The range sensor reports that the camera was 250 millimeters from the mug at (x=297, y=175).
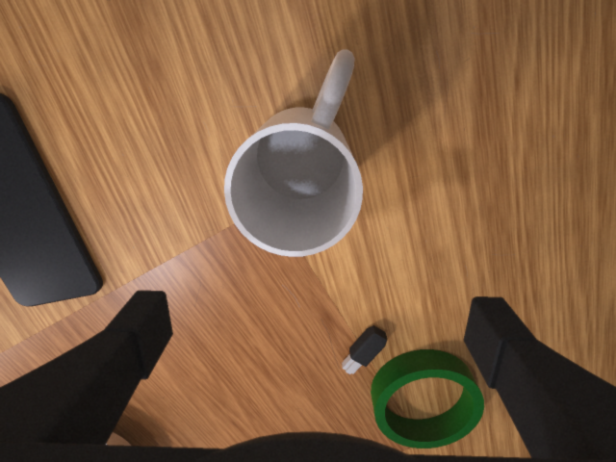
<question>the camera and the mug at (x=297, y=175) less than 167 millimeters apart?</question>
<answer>no</answer>
